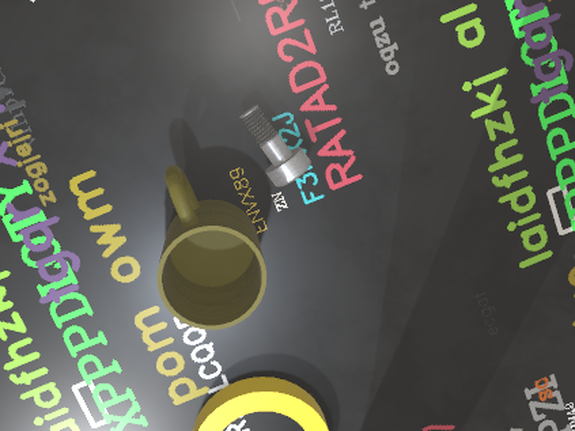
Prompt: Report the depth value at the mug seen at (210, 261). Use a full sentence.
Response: The range from the camera to the mug seen at (210, 261) is 50.5 cm.

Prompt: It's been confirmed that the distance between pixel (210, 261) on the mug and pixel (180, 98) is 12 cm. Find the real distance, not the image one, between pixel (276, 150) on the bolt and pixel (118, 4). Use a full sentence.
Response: Pixel (276, 150) on the bolt and pixel (118, 4) are 14.5 cm apart.

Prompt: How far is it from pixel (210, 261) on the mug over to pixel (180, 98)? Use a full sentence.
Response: The straight-line distance between pixel (210, 261) on the mug and pixel (180, 98) is 12 cm.

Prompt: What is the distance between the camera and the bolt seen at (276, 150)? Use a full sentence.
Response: Relative to the camera, the bolt seen at (276, 150) sits at a depth of 47.4 cm.

